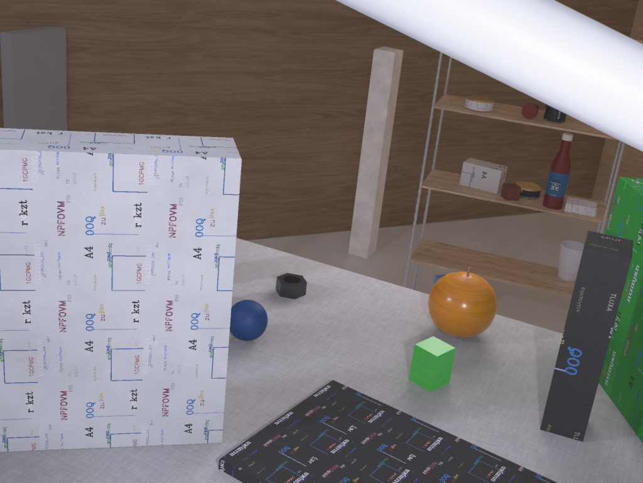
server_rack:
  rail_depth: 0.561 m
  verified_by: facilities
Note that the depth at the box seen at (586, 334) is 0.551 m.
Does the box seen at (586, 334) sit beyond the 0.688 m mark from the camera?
No
